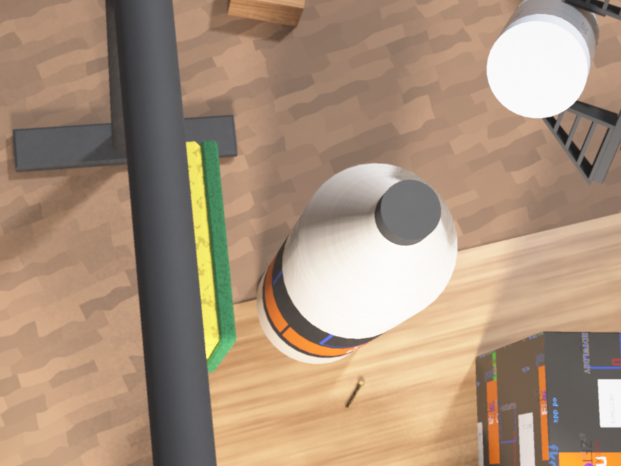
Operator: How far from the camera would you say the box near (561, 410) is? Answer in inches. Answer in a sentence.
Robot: The depth is 29.5in.
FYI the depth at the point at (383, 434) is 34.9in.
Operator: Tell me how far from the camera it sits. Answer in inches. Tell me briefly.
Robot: 34.9in.
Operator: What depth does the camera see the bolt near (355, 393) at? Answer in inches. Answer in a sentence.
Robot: The depth is 34.9in.
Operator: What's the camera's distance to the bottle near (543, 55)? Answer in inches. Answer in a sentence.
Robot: The depth is 22.9in.
